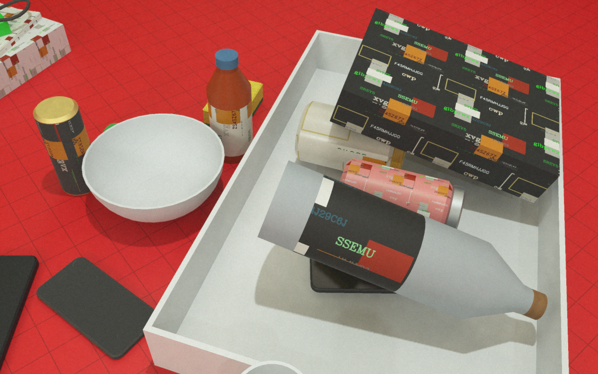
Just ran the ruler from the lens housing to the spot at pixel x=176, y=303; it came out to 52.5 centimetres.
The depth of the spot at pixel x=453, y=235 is 50.4 centimetres.
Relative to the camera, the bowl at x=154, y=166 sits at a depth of 70.2 centimetres.
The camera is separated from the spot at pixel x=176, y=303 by 52.5 centimetres.
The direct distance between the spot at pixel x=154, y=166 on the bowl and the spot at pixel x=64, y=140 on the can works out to 12.4 centimetres.
